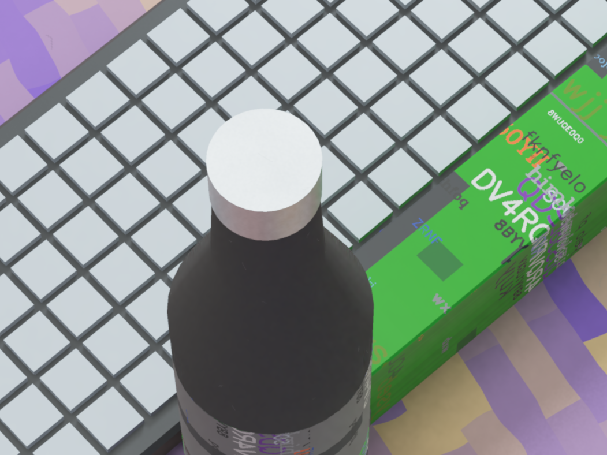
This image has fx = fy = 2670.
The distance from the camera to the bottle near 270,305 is 73 cm.
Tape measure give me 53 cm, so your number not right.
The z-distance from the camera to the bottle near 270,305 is 53 cm.
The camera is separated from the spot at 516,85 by 68 cm.
